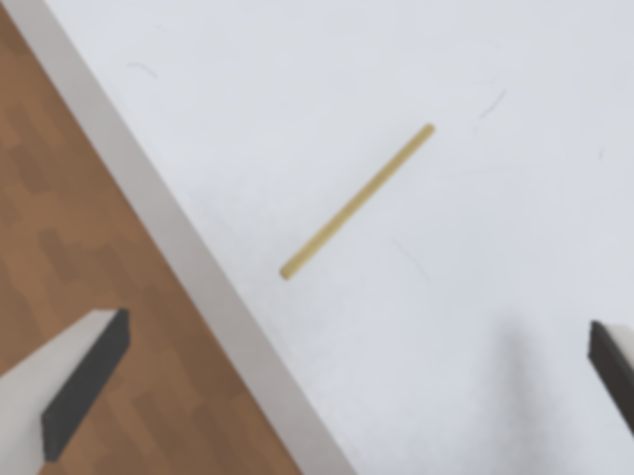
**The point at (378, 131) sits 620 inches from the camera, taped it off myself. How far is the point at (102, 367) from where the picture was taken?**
5.2 inches

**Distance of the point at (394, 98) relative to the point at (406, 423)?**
3.4 inches

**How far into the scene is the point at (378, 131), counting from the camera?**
Roughly 8.1 inches. The 620 inches figure must have the wrong number or unit.

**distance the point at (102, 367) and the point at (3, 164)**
30 inches

